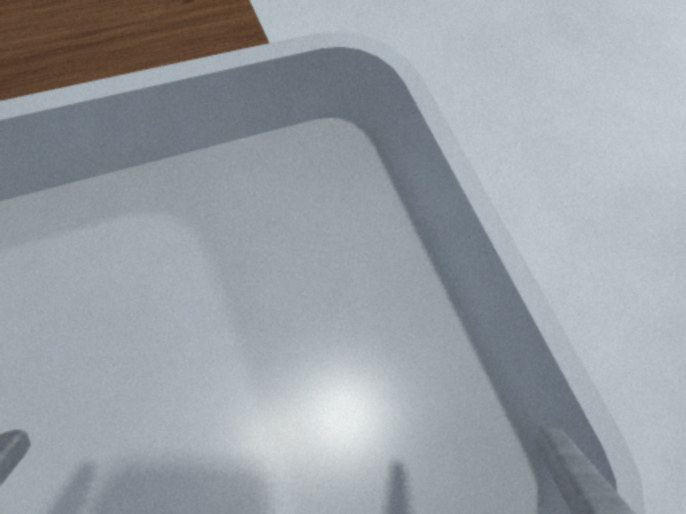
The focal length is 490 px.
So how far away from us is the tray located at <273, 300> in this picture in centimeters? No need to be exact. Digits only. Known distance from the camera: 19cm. 19
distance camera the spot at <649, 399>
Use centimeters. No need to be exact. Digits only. 20
